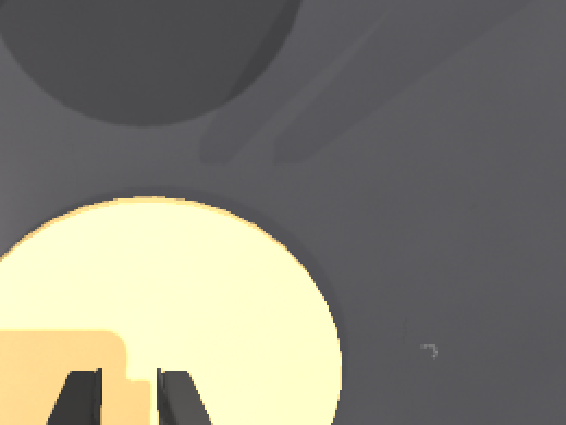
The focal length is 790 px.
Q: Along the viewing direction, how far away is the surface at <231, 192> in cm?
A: approx. 18.8 cm
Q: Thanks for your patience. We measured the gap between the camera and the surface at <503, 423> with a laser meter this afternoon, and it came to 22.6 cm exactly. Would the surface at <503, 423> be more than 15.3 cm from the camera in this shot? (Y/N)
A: Y
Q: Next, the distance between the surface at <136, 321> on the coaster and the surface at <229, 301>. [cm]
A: approx. 2.3 cm
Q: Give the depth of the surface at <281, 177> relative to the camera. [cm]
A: approx. 19 cm
